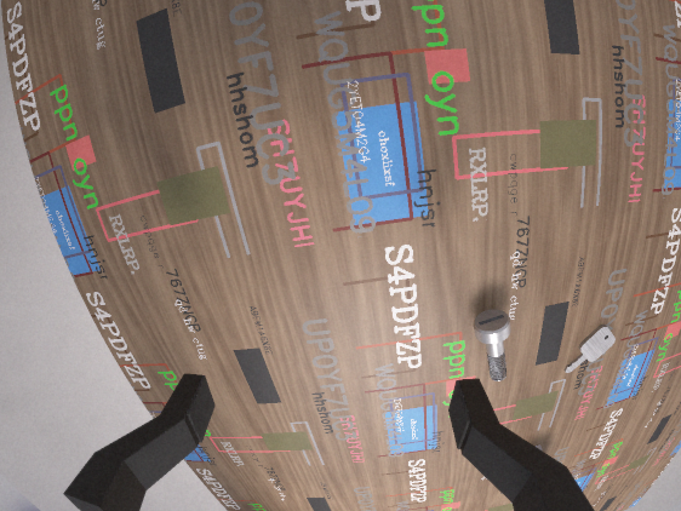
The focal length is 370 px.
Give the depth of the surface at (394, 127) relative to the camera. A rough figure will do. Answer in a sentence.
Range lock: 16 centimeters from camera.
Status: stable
In camera coordinates, the surface at (394, 127) has a depth of 16 centimeters.
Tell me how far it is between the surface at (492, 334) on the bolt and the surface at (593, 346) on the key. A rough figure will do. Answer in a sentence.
The 3D distance between the surface at (492, 334) on the bolt and the surface at (593, 346) on the key comes to 10 centimeters.
